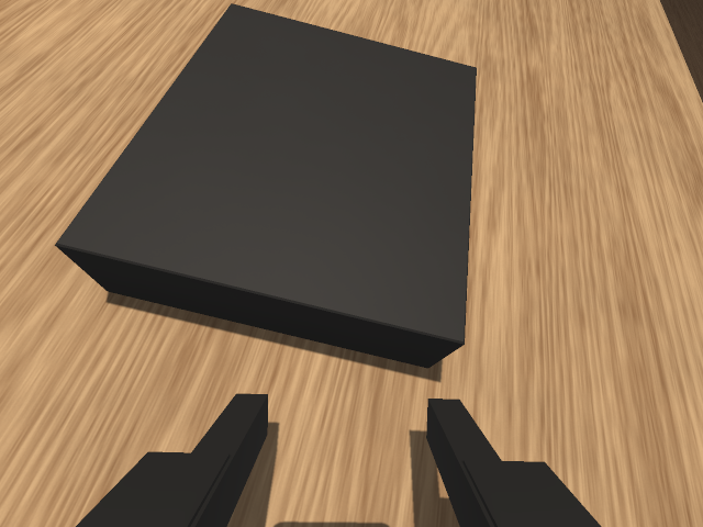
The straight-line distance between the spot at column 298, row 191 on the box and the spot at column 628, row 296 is 228 millimetres.
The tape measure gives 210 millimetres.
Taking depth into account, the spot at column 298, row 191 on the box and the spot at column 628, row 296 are 210 millimetres apart.
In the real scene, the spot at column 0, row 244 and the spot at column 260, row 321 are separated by 141 millimetres, point to point.
